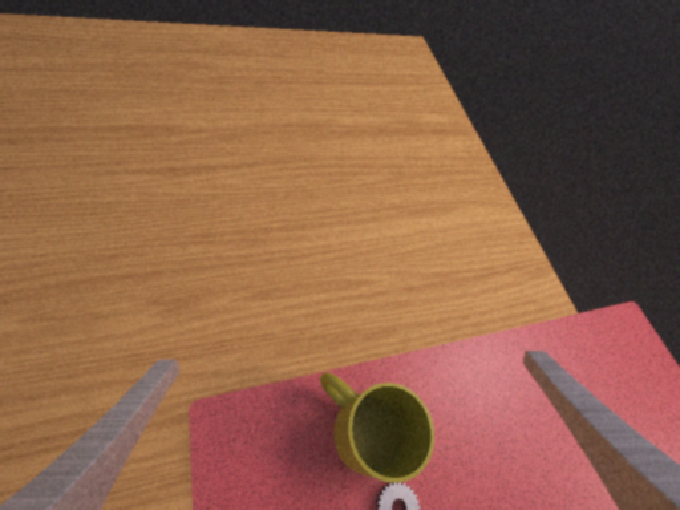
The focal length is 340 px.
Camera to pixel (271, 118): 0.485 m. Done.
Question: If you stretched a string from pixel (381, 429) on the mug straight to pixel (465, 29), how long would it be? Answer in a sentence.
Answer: Taking depth into account, pixel (381, 429) on the mug and pixel (465, 29) are 2.333 m apart.

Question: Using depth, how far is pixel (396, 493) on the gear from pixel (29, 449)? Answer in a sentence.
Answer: A straight line from pixel (396, 493) on the gear to pixel (29, 449) would be 0.289 m long.

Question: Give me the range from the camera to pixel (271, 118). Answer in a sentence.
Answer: Along the camera's viewing axis, pixel (271, 118) is 0.485 m out.

